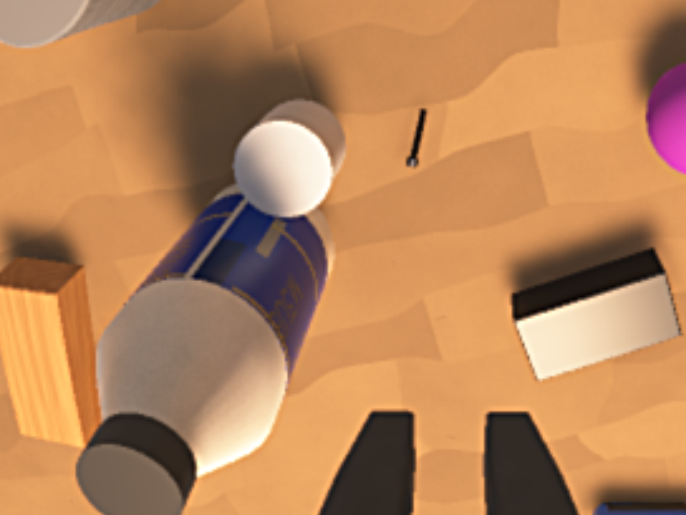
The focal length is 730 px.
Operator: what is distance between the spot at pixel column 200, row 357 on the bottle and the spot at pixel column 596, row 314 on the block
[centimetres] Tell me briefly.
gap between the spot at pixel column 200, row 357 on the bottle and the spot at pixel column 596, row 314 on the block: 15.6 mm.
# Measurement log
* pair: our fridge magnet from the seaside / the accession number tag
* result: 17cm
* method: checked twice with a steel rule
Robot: Roughly 15.6cm. The 15.6 mm figure must have the wrong number or unit.
